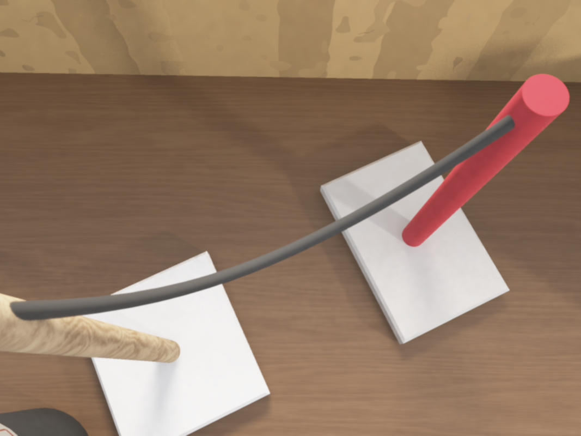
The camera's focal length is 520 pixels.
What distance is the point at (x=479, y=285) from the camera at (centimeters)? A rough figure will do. 36 cm
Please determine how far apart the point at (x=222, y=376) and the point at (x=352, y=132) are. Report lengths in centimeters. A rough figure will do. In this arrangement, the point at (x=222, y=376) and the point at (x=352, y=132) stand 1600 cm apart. 1600 cm can't be right. It looks like about 20 cm.
